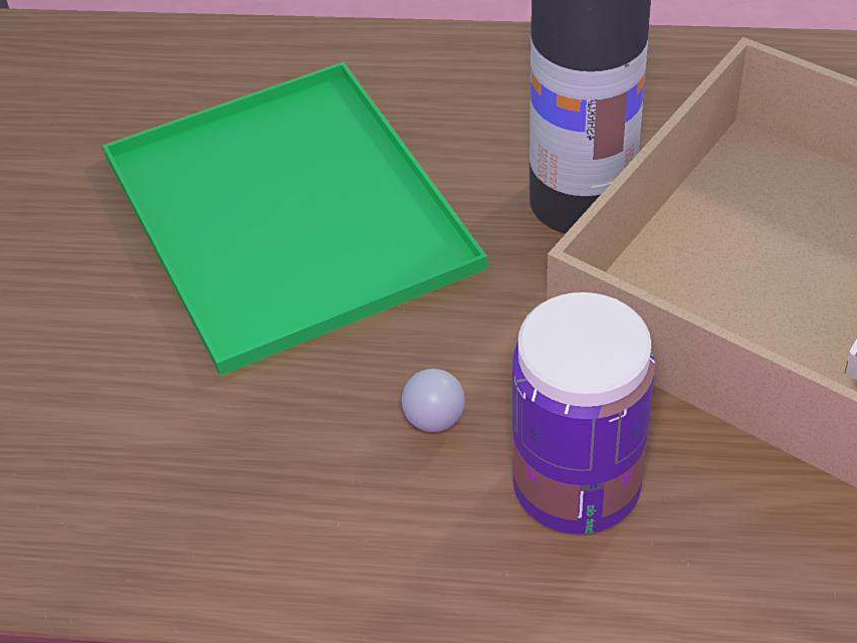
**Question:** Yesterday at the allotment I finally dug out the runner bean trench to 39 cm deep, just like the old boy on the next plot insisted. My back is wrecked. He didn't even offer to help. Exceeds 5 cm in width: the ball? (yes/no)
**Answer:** no

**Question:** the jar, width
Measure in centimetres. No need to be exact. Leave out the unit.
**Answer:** 8

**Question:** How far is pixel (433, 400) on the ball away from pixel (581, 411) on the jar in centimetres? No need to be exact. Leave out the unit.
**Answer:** 14

